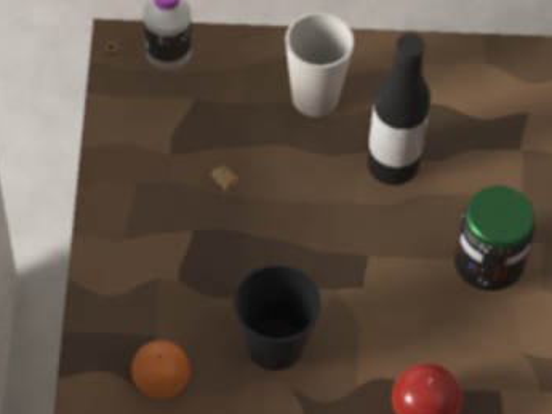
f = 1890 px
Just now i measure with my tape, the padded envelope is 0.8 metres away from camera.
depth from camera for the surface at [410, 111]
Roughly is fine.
2 metres
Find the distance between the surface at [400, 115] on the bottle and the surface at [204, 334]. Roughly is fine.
0.3 metres
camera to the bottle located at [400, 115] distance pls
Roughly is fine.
2 metres
